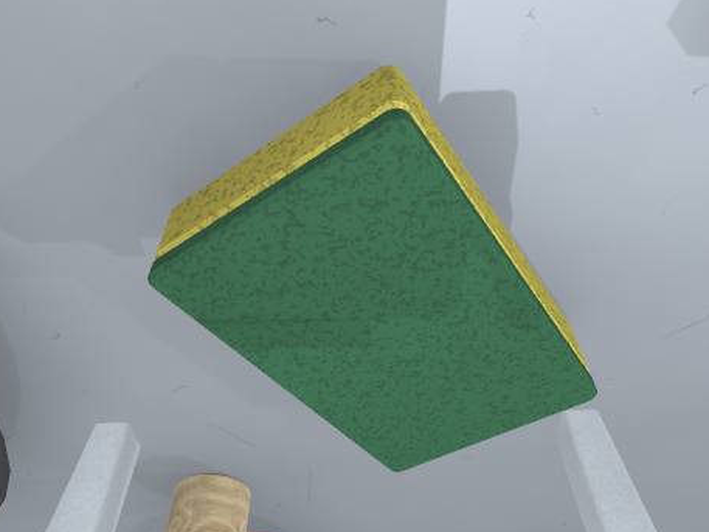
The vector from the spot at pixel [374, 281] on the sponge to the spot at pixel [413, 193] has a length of 2.3 cm.
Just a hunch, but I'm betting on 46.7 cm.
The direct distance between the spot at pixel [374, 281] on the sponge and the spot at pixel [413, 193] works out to 2.3 cm.
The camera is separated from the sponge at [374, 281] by 12.2 cm.
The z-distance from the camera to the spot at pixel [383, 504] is 24.1 cm.
